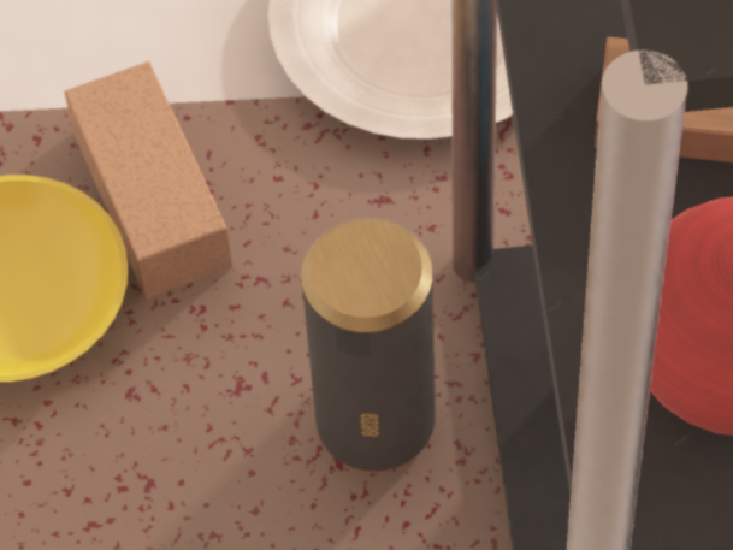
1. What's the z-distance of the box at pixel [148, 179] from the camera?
1248 millimetres
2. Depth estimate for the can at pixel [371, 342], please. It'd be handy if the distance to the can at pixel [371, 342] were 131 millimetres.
1105 millimetres
